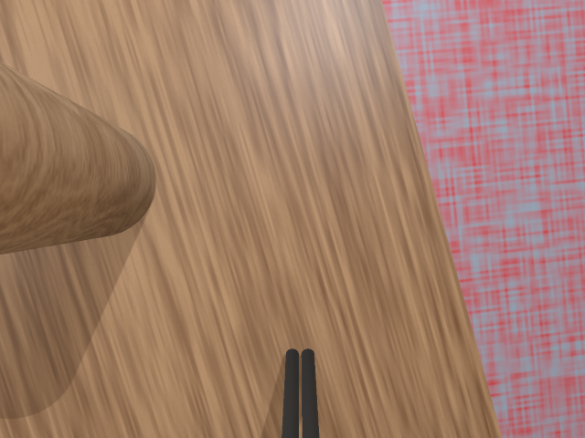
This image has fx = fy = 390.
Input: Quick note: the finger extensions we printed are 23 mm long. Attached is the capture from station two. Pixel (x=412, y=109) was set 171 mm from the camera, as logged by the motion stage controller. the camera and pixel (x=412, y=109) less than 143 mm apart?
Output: no
